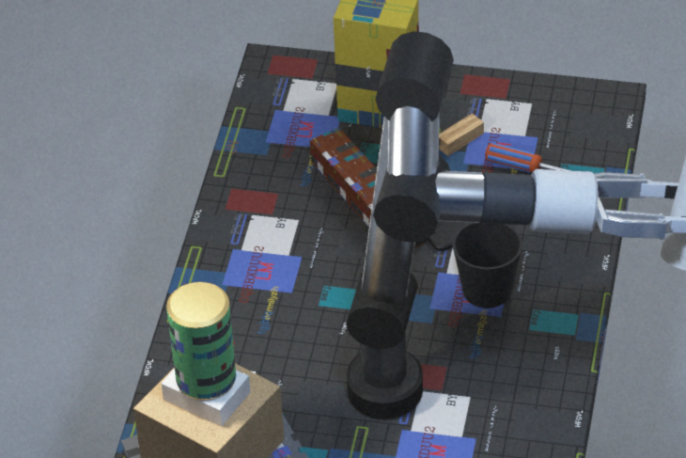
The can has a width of 6 centimeters.
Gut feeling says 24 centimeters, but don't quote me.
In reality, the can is 6 centimeters wide.
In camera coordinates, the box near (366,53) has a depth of 326 centimeters.
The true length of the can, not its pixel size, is 13 centimeters.
